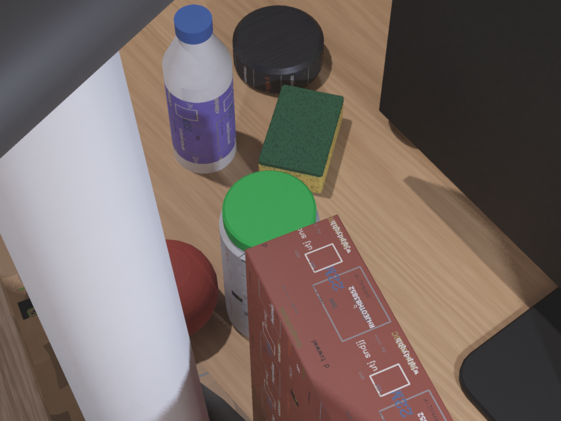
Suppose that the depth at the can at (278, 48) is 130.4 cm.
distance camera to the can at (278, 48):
130.4 cm
